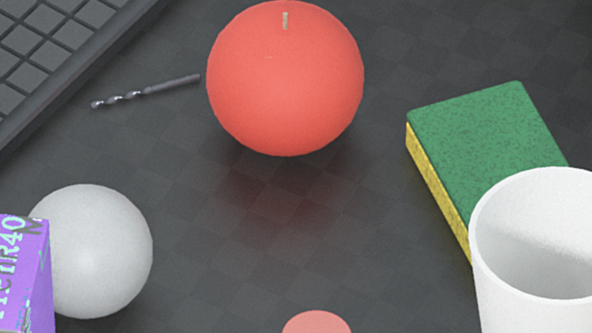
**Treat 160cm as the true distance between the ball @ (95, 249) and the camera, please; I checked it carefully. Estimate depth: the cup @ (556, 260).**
161cm

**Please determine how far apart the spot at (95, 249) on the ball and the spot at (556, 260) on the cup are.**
16cm

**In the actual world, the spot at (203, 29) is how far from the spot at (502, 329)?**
22cm

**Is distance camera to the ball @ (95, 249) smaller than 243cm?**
yes

